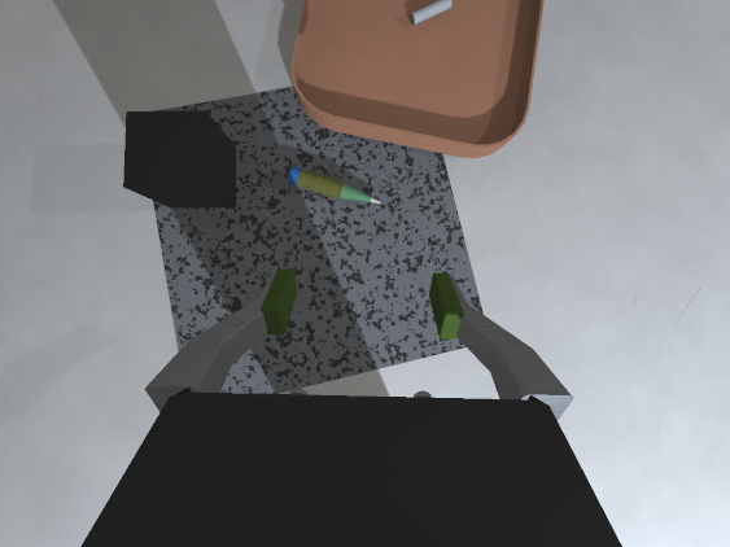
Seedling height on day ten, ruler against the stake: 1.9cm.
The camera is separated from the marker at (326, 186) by 26.4cm.
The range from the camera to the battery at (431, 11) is 28.1cm.
